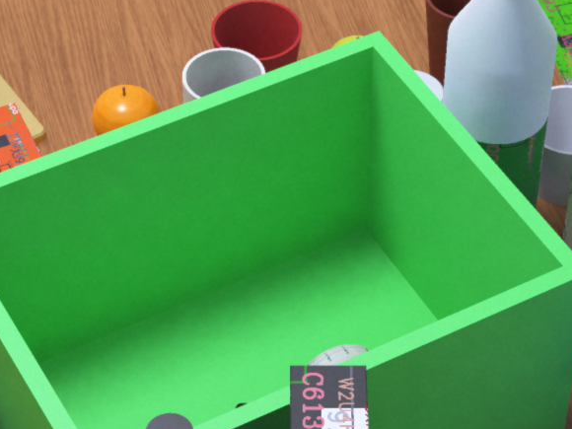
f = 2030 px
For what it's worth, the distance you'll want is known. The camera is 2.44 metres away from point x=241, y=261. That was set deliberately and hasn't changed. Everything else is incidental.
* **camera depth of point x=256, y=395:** 2.34 metres
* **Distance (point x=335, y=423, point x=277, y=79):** 0.54 metres
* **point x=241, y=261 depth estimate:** 2.44 metres
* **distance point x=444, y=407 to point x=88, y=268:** 0.46 metres
